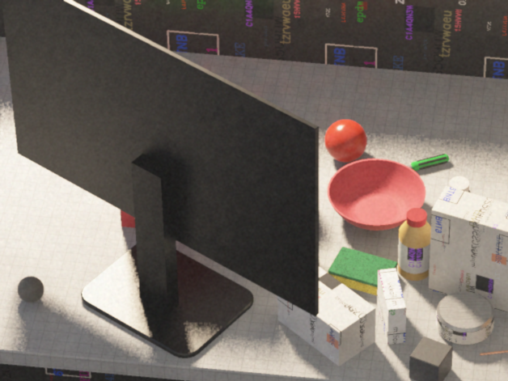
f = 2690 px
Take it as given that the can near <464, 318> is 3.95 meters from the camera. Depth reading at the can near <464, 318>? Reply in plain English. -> Relative to the camera, the can near <464, 318> sits at a depth of 3.95 meters.
